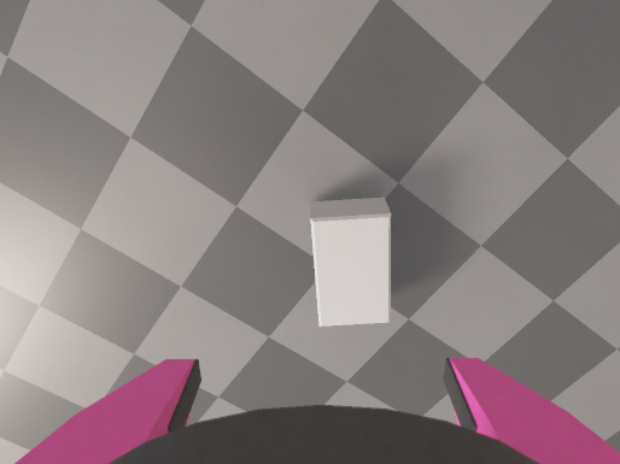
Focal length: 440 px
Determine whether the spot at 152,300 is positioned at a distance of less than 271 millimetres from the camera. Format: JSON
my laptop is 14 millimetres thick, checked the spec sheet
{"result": true}
